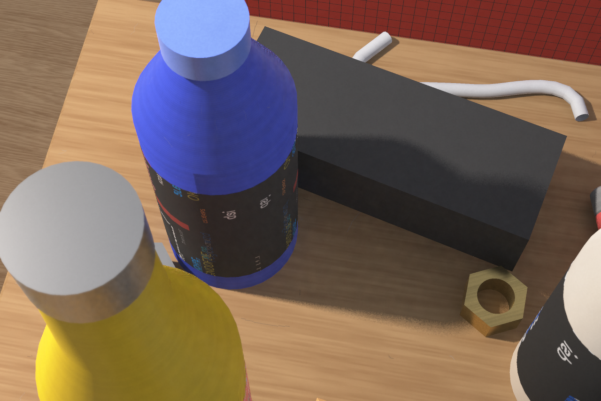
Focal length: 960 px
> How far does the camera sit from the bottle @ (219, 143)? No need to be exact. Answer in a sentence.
The depth is 0.33 meters.
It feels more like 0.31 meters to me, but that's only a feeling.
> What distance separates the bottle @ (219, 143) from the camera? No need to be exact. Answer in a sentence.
The depth is 0.33 meters.
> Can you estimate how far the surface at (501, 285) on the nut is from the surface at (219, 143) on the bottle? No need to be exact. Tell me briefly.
About 0.16 meters.
